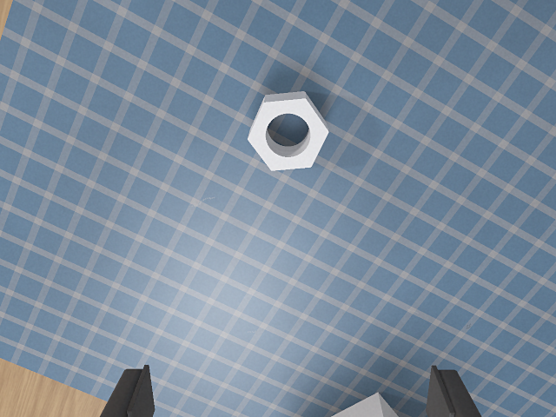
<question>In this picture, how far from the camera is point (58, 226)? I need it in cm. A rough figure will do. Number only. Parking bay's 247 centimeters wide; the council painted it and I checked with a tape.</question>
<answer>22</answer>
